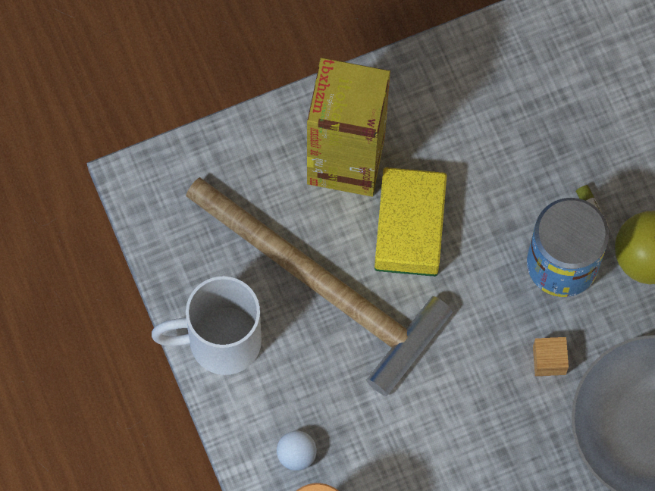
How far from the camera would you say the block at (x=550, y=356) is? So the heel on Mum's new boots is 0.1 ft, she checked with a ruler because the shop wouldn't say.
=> 9.5 ft
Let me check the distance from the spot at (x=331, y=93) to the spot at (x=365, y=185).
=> 0.6 ft
